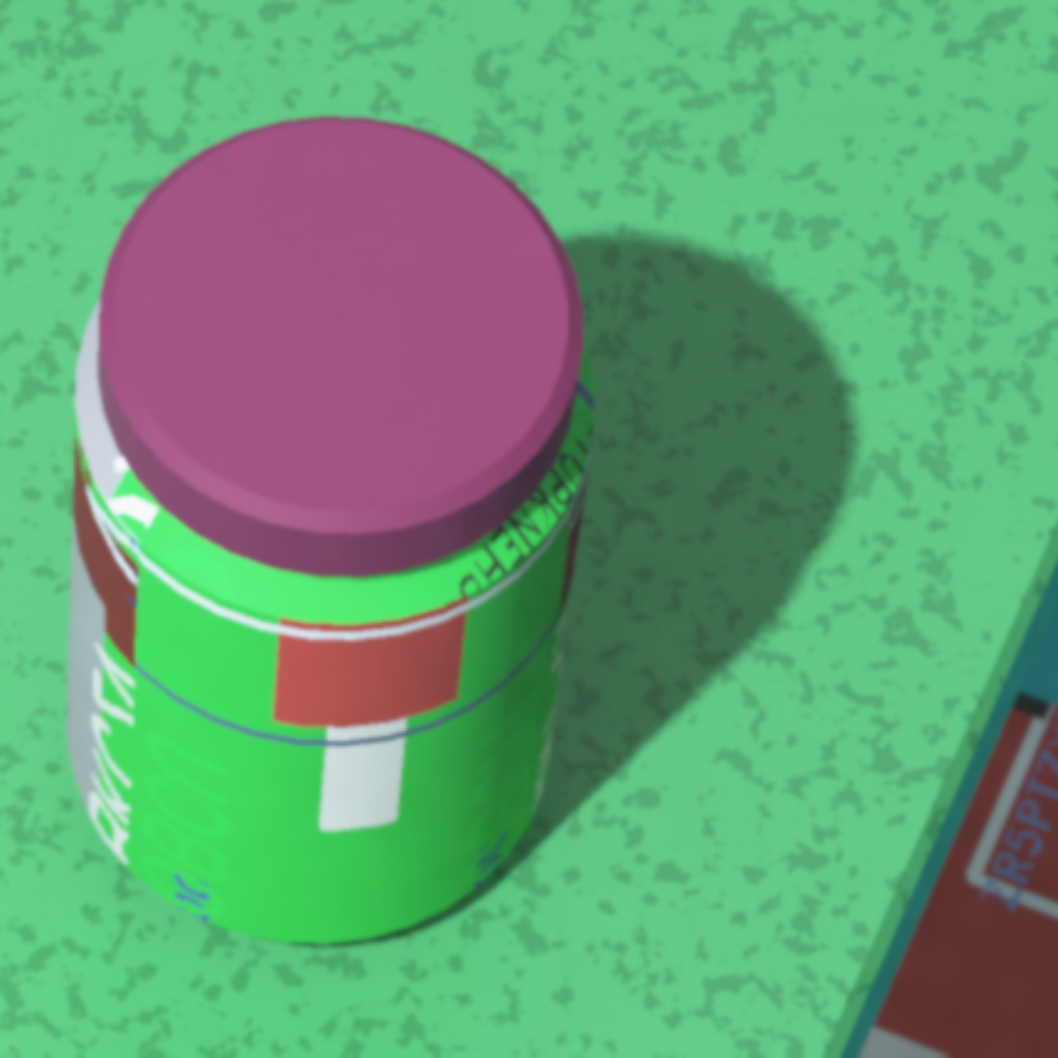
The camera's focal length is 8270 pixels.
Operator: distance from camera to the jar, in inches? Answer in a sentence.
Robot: The depth is 39.4 in.
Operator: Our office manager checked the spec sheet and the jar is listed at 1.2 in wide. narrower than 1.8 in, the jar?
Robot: yes
